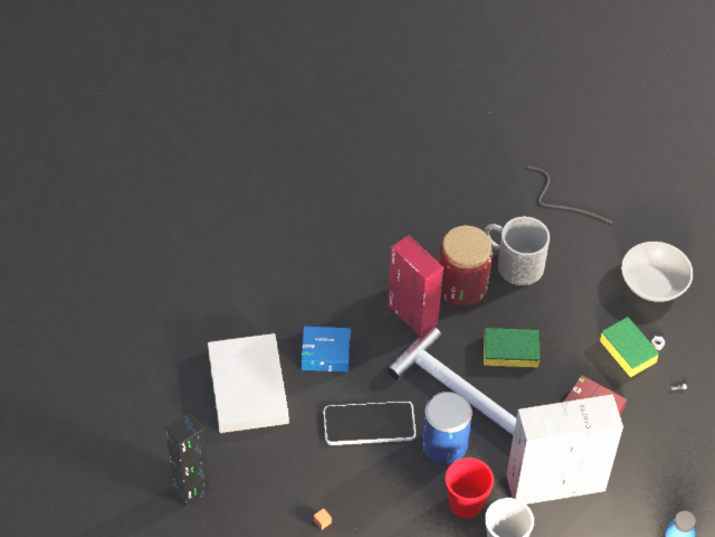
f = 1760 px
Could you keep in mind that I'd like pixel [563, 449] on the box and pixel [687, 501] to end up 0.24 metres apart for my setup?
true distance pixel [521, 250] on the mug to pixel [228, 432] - 0.62 metres
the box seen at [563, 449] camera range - 2.68 metres
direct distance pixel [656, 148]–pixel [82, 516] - 1.24 metres
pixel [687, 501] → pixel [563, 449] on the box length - 0.27 metres
